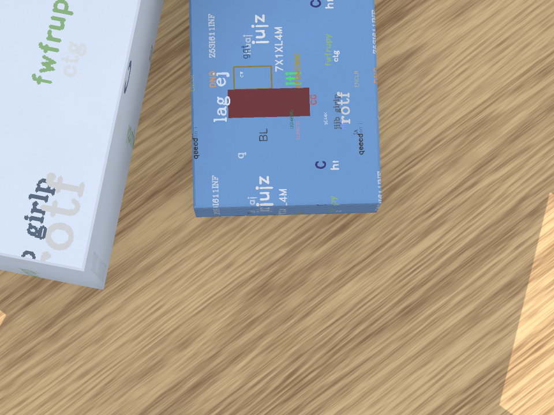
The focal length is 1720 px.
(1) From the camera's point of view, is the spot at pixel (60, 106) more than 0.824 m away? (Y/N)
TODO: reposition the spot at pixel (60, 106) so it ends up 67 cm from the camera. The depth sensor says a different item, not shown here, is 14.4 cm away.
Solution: N
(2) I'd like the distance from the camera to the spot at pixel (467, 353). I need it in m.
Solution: 0.619 m
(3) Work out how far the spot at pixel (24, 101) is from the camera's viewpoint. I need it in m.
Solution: 0.557 m
